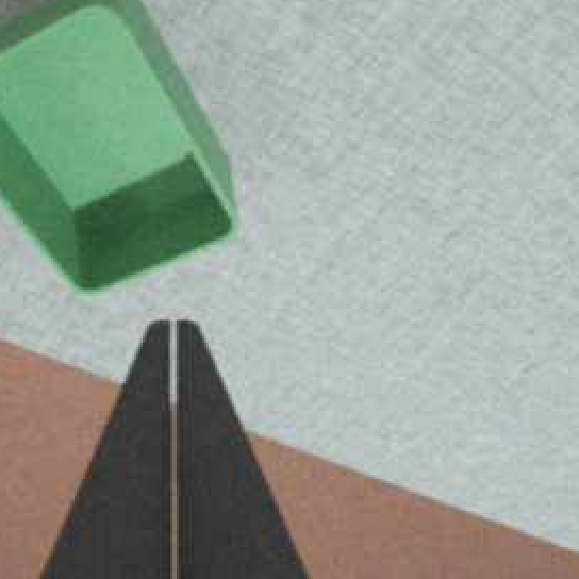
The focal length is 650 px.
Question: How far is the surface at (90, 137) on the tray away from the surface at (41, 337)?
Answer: about 134 mm

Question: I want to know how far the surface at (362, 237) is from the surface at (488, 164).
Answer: about 66 mm

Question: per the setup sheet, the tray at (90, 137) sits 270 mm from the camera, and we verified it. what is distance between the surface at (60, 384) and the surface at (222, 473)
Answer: about 1412 mm

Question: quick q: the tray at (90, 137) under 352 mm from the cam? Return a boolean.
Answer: true

